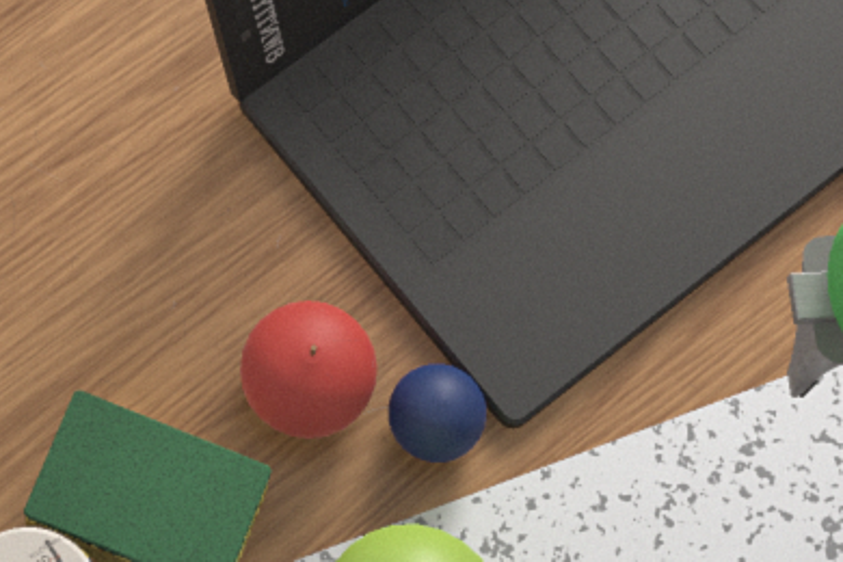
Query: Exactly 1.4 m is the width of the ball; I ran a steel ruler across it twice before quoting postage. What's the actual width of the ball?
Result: 1.4 m can't be right. It looks like about 0.04 m.
